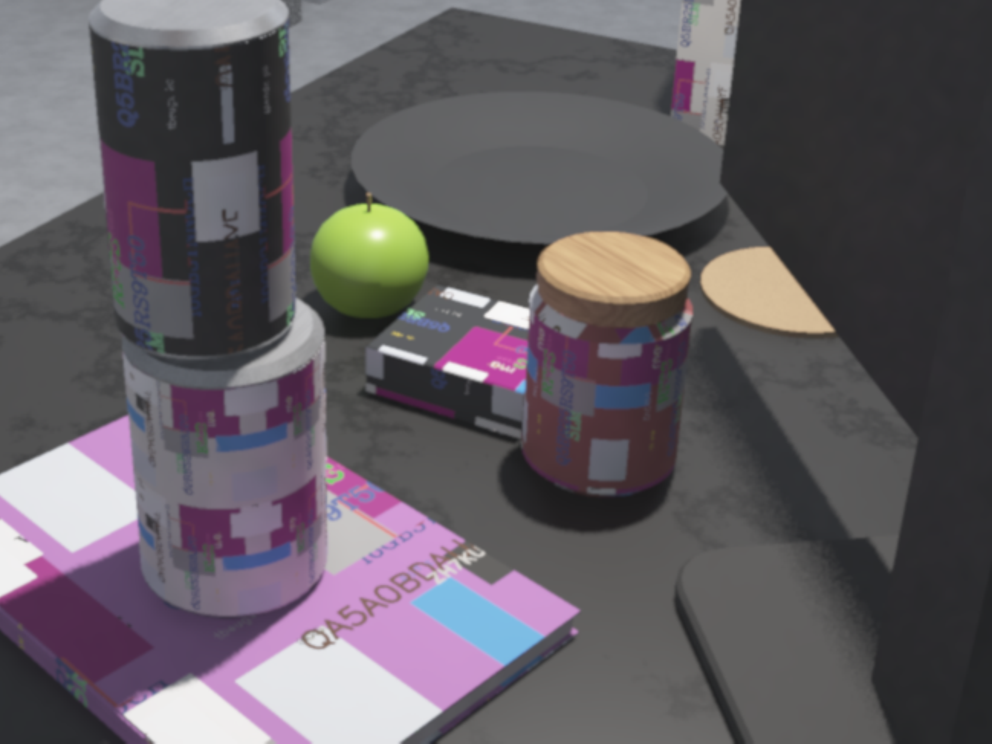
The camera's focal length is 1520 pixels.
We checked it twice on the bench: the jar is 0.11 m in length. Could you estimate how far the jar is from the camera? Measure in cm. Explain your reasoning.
Actual size ≈ 11.0 cm (as stated)
Opposite edges: (600, 495), (615, 232)
Size in pixels = √((615 - 600)² + (495 - 232)²) = 263 px
Depth = focal length × actual size / size in pixels = 1520 × 11.0 / 263 = 63.6 cm
